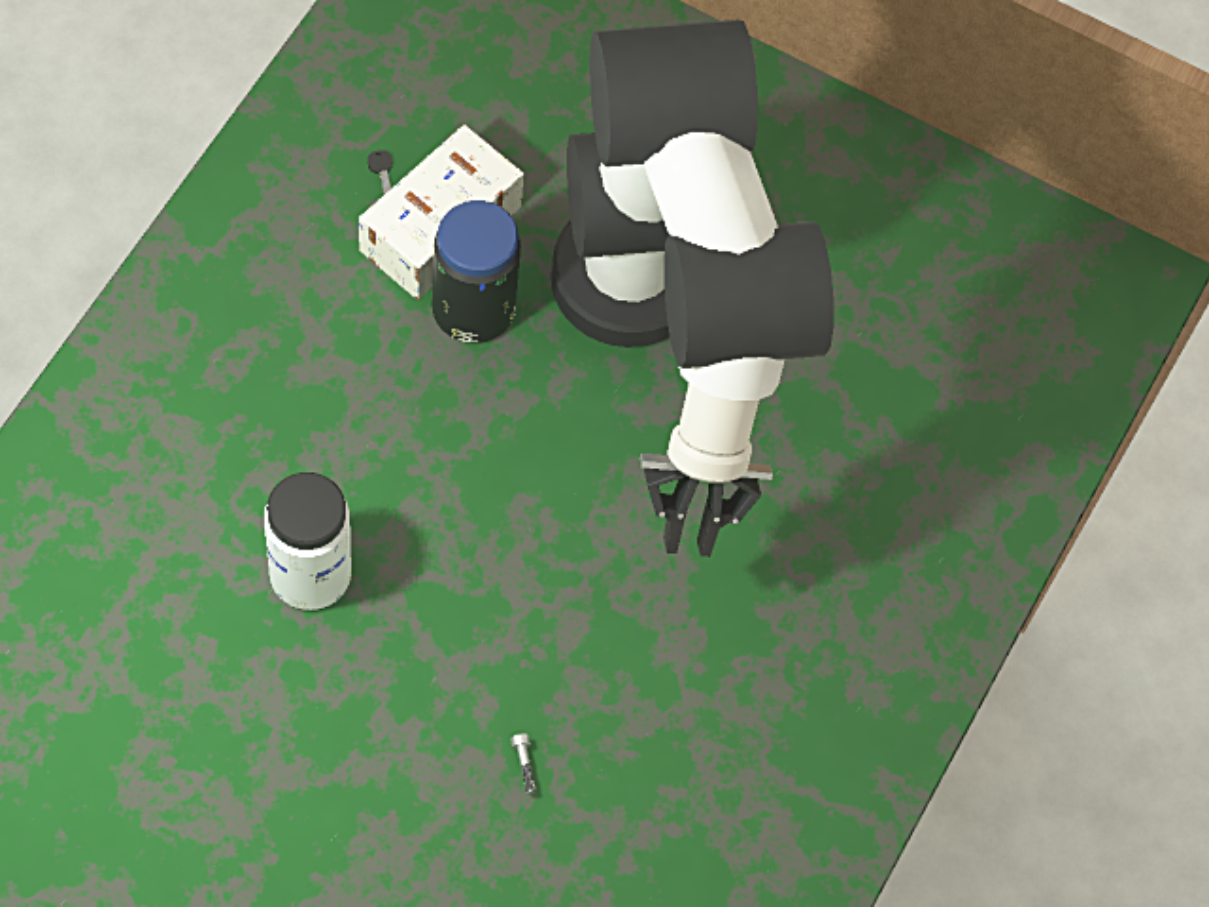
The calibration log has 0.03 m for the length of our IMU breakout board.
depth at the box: 2.37 m
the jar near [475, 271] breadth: 0.07 m
